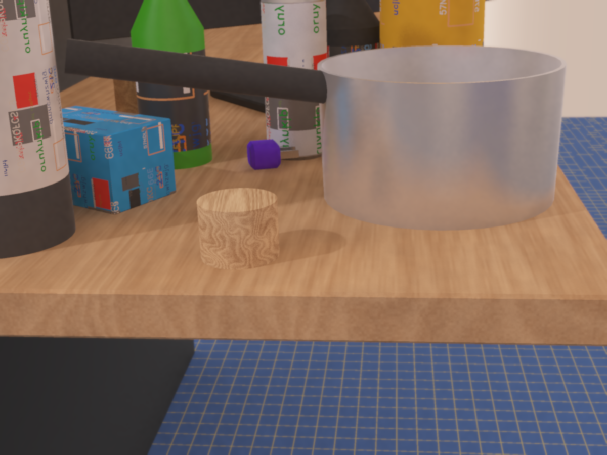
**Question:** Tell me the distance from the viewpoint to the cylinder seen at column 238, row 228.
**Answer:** 50.9 cm.

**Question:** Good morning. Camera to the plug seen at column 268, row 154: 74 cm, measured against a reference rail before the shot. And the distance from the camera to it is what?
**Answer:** 74 cm.

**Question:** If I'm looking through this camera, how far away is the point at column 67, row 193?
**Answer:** 59.4 cm.

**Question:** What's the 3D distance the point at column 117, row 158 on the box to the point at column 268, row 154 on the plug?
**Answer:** 14.7 cm.

